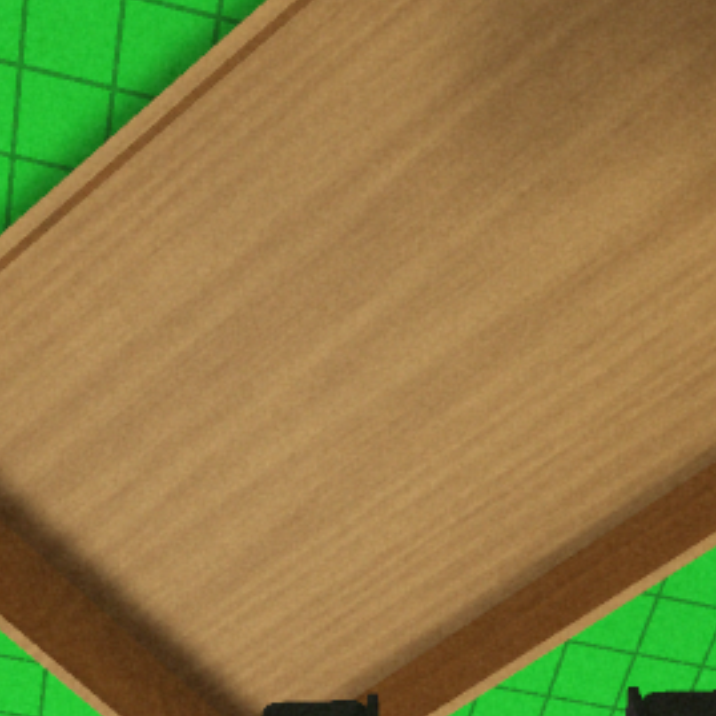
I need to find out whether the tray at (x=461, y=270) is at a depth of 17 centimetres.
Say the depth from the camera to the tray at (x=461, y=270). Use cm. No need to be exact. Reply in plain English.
The camera sees the tray at (x=461, y=270) at a depth of 23 centimetres.
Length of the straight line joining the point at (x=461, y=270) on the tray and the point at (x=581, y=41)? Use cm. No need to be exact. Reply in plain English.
The point at (x=461, y=270) on the tray and the point at (x=581, y=41) are 7 centimetres apart.
